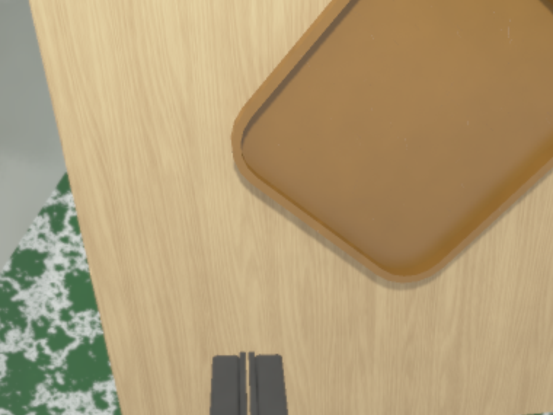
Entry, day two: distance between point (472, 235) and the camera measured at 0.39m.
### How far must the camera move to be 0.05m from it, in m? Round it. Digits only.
0.34

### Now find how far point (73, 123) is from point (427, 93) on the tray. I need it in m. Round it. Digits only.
0.24

